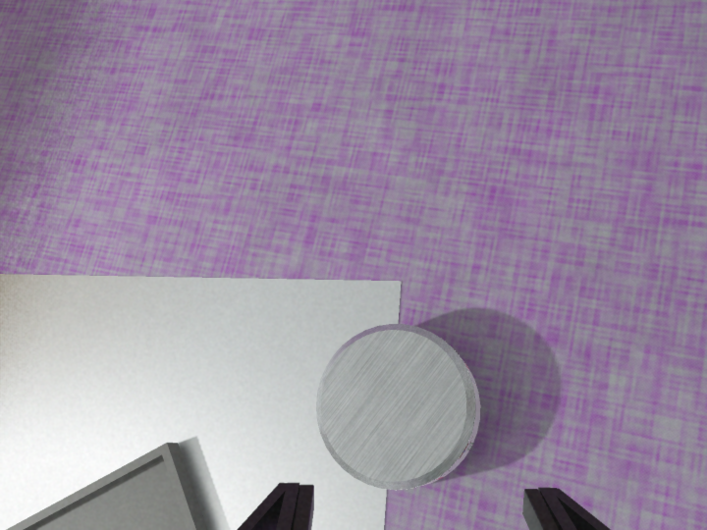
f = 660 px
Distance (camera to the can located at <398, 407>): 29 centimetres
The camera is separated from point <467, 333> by 32.1 centimetres.
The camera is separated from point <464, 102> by 35.5 centimetres.
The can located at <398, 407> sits 29 centimetres from the camera.
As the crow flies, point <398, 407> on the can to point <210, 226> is 15.9 centimetres.
